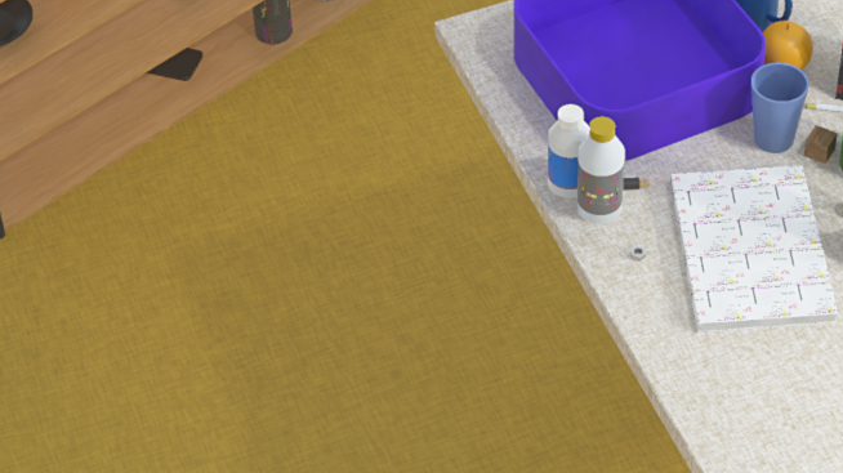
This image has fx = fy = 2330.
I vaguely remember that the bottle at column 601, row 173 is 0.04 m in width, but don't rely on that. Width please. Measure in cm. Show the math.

Distance from the camera ≈ 273.6 cm
Edge pixels: (577, 169), (622, 171)
Span in pixels = √((622 − 577)² + (171 − 169)²) = 45 px
Physical span = distance from the camera × span in pixels / focal length = 273.6 × 45 / 2330 = 5.3 cm
